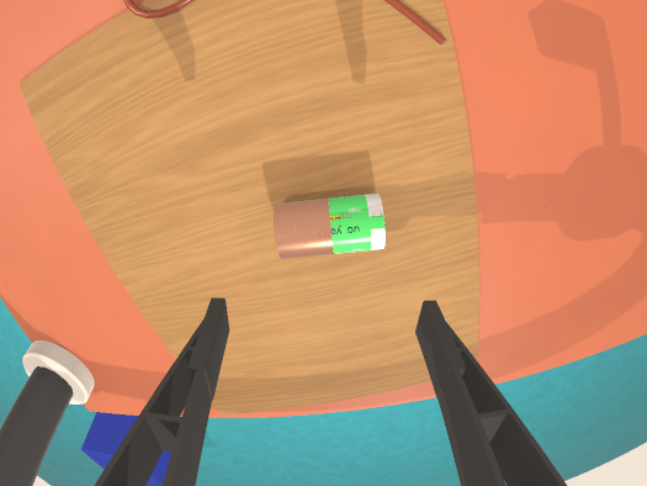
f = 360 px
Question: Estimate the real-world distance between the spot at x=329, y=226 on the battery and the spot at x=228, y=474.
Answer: around 2811 mm

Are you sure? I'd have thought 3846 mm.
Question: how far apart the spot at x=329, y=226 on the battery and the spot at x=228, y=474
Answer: around 2811 mm

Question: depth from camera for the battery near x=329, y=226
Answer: around 195 mm

